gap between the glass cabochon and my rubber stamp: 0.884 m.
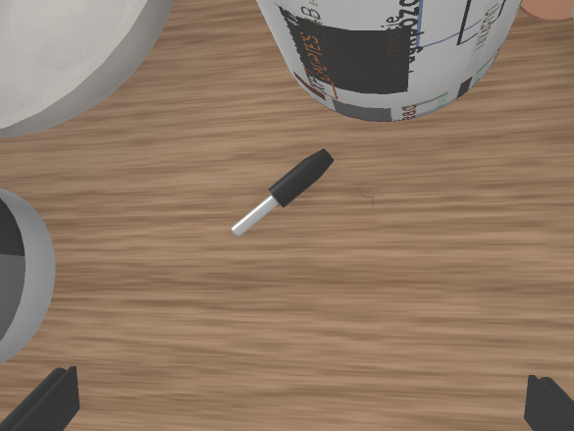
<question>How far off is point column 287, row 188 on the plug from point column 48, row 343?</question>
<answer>around 0.103 m</answer>
